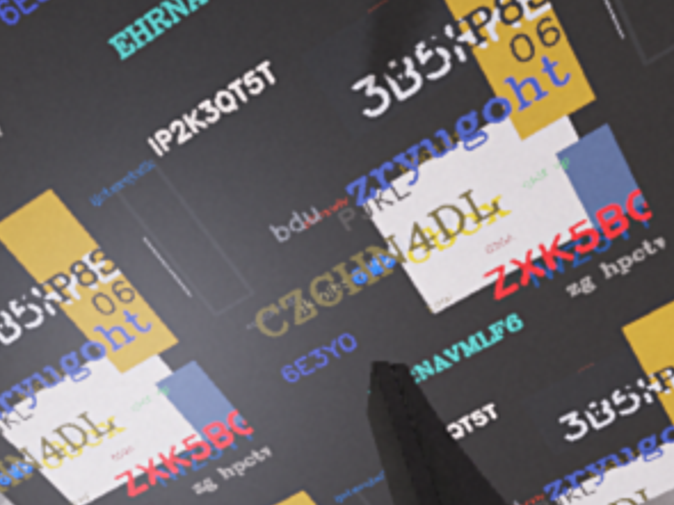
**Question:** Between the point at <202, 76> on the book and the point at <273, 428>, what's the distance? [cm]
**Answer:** 7.5cm

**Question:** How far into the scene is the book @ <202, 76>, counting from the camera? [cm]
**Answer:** 12.7cm

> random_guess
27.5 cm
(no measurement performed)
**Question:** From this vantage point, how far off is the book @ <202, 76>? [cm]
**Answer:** 12.7cm

